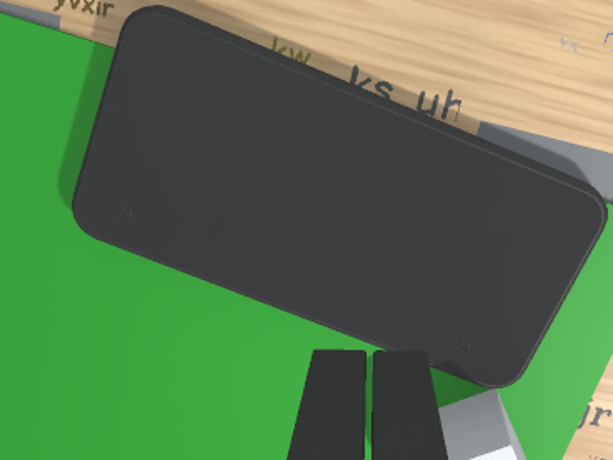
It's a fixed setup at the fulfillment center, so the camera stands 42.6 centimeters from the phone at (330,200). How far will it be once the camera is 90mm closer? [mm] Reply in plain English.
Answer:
It works out to 336mm.
